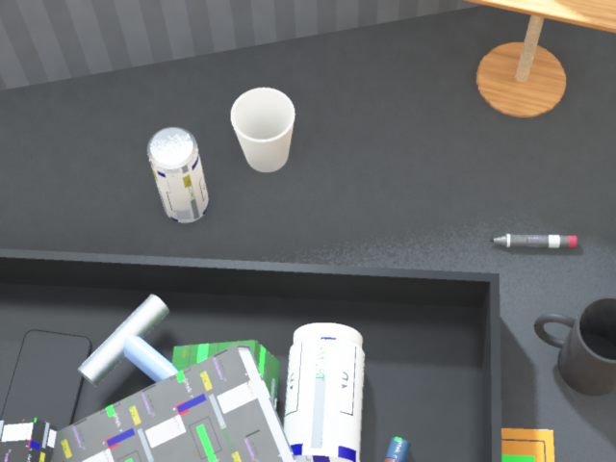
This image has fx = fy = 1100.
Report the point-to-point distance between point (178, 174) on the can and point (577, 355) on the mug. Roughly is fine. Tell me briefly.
roughly 18in
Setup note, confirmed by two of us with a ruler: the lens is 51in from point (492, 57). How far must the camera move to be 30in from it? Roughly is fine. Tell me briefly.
Going by the figure you gave, it's 21in.
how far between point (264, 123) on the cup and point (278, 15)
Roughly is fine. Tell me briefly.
I get 5in.
